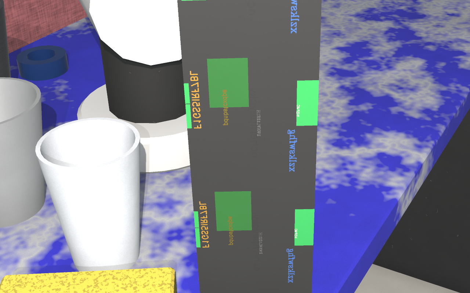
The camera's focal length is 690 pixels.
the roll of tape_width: 5.3cm
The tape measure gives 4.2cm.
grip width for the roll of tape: 4.2cm
